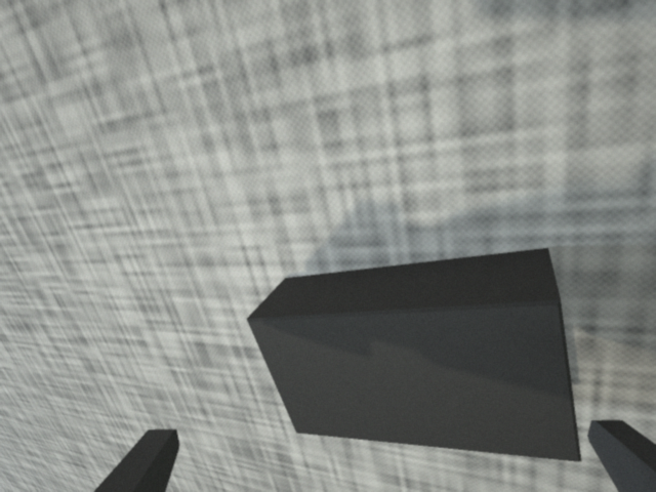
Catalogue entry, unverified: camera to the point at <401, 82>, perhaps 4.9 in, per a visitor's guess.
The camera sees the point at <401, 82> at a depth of 4.1 in.
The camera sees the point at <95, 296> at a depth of 7.9 in.
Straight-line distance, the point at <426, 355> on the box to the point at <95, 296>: 6.9 in.
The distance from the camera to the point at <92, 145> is 6.2 in.
